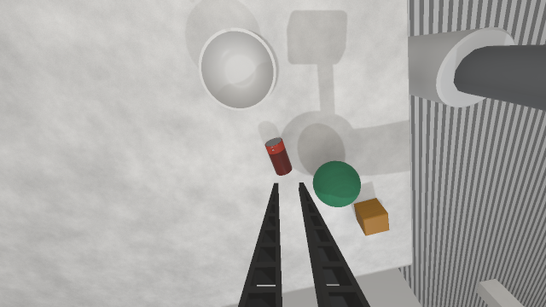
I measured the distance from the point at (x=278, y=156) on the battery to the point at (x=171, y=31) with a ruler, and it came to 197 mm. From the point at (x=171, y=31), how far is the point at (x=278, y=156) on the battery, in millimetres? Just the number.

197

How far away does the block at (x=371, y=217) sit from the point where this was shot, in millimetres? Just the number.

318

